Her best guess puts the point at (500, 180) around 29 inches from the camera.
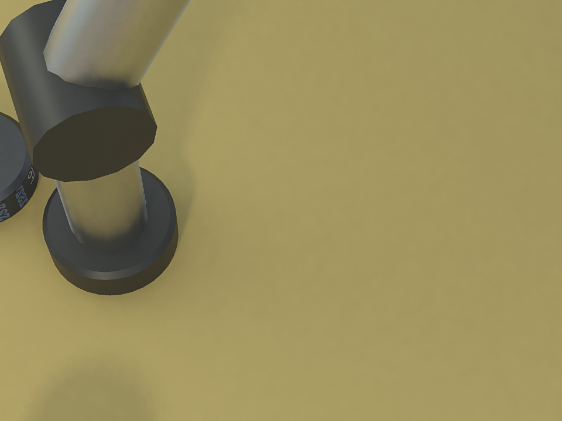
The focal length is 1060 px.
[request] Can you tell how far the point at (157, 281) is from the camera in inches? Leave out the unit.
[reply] 29.8
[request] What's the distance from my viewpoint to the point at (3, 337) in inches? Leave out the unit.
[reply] 28.9
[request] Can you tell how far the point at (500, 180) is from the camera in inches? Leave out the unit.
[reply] 31.6
